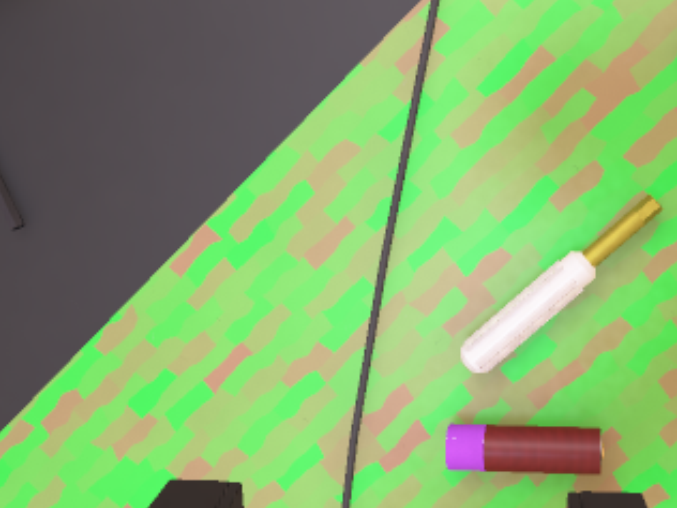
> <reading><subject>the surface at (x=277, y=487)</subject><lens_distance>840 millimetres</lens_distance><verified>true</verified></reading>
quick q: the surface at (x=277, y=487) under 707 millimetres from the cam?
no
